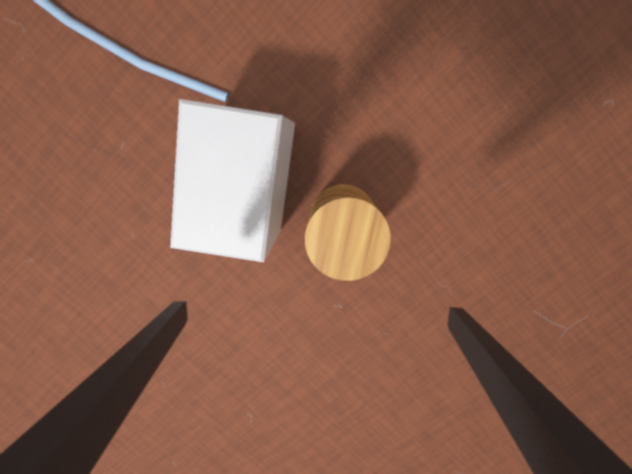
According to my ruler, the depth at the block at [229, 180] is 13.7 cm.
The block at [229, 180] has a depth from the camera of 13.7 cm.
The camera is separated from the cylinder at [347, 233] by 14.8 cm.
